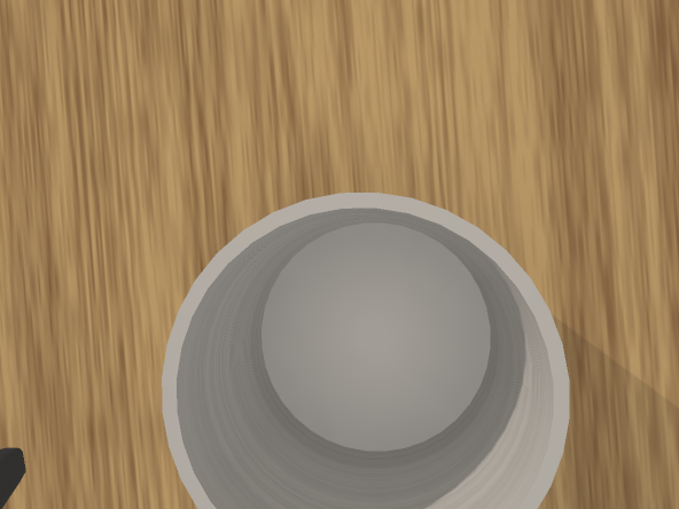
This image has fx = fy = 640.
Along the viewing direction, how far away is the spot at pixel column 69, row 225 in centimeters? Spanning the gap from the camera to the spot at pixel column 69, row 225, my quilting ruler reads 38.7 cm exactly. 38.7 cm
